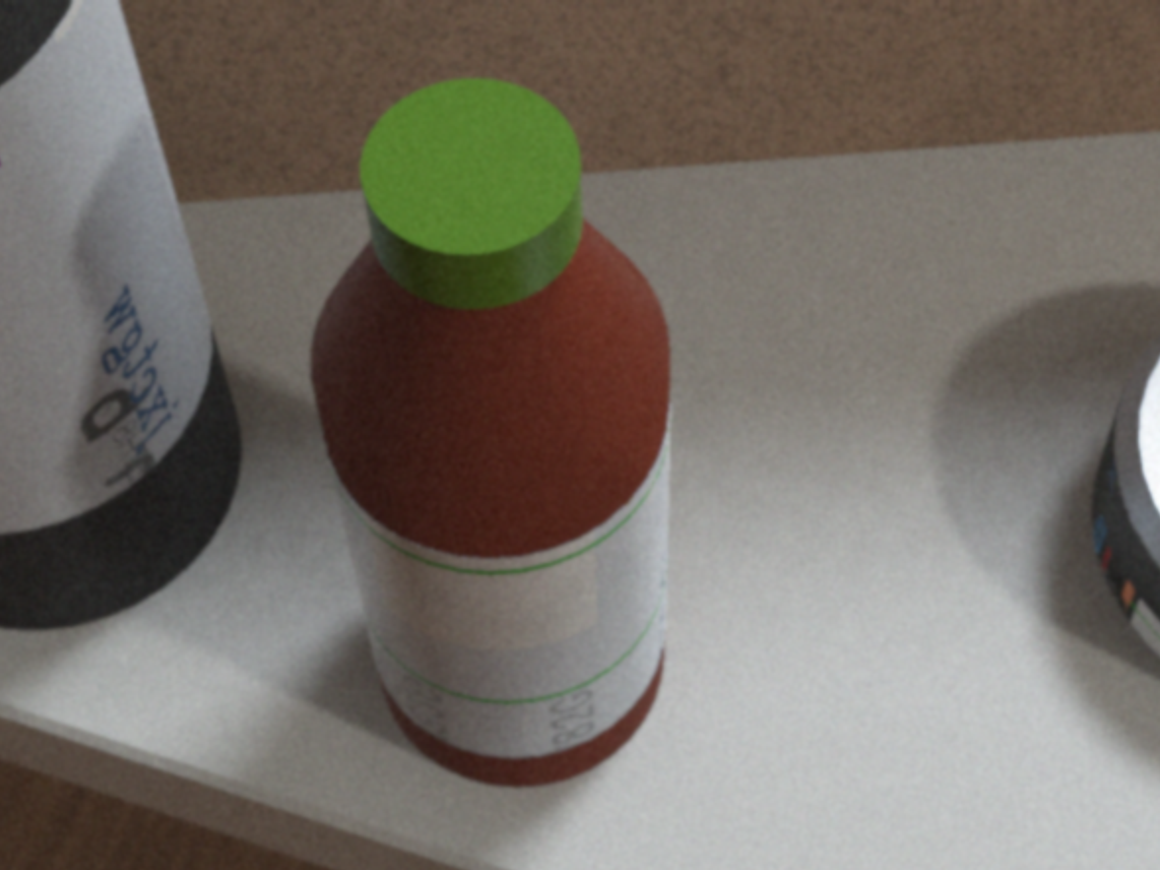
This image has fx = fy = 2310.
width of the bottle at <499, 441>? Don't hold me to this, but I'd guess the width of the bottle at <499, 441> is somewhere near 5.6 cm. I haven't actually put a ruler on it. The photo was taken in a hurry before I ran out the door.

5.3 cm.

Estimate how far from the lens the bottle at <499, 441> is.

33.5 cm.

